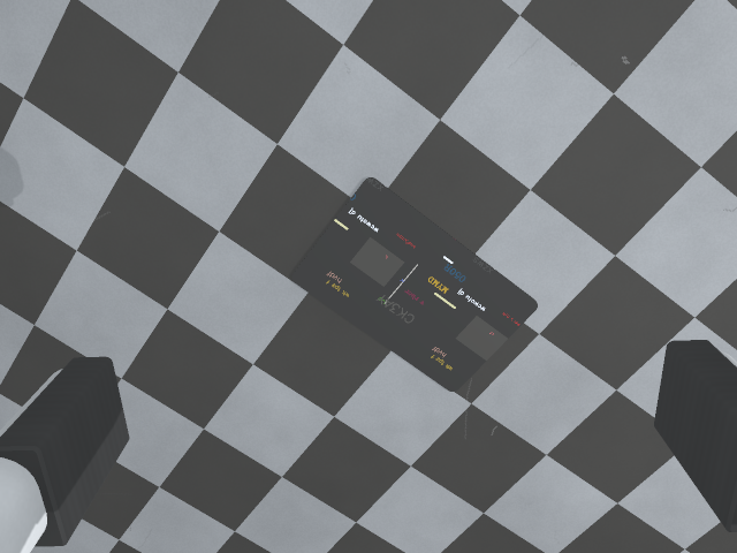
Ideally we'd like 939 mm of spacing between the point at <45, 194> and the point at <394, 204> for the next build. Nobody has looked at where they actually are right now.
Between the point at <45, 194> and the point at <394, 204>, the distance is 137 mm.
